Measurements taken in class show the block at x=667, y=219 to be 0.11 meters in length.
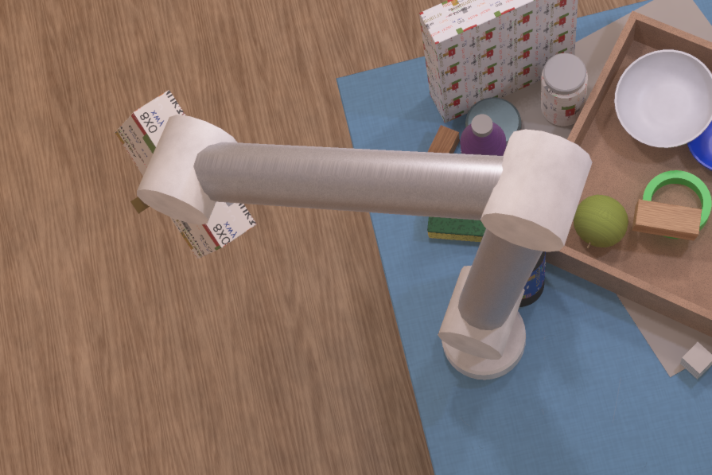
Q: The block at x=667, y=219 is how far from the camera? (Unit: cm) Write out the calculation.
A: Physical size ≈ 11.0 cm (your figure)
Opposite edges: (634, 214), (699, 225)
Size in pixels = √((699 - 634)² + (225 - 214)²) = 66 px
Focal length ≈ 1630 px
Distance = focal length × physical size / size in pixels = 1630 × 11.0 / 66 = 271.7 cm
